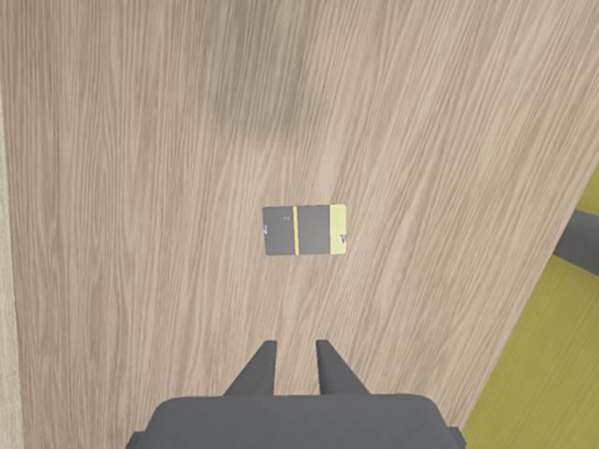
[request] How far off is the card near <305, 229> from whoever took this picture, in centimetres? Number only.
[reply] 31
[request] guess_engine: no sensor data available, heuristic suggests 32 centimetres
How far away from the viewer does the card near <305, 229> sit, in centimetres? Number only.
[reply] 31
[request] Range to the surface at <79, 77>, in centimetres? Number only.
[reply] 28
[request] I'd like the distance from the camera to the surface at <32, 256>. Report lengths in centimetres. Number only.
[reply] 33
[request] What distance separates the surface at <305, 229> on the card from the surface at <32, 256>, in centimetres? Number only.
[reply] 30
